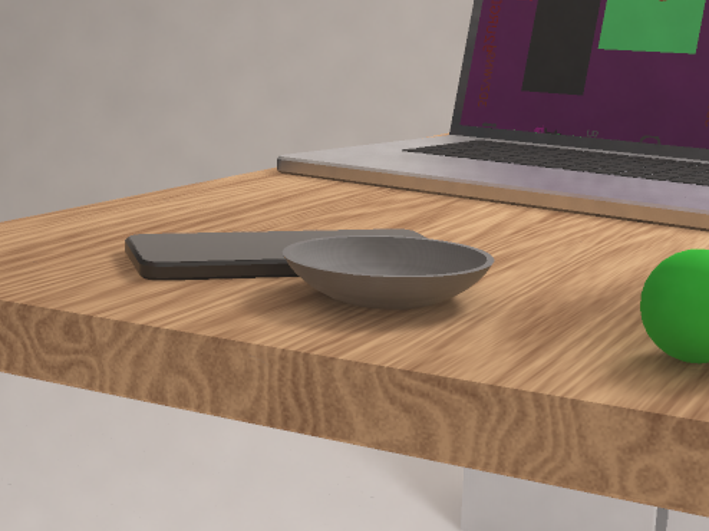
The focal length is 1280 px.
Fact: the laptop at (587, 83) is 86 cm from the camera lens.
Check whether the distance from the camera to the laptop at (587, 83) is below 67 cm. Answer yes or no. No.
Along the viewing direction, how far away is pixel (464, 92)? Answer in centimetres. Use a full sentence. The camera is separated from pixel (464, 92) by 92 cm.
